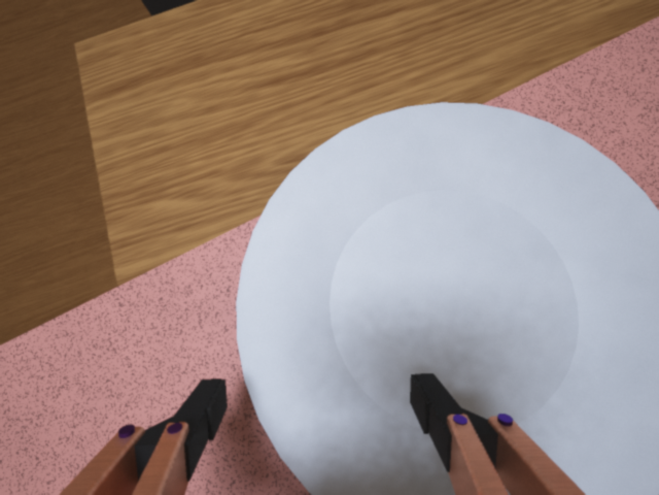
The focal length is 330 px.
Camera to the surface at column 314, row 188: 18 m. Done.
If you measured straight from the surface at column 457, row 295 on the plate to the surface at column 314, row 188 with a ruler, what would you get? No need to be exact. Approximately 10 centimeters.
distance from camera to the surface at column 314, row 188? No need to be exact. It looks closer to 18 centimeters, so I'd double-check that 18 m.
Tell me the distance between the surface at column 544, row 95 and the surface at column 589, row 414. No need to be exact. Approximately 17 centimeters.
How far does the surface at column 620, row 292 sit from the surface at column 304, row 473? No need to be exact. Approximately 18 centimeters.
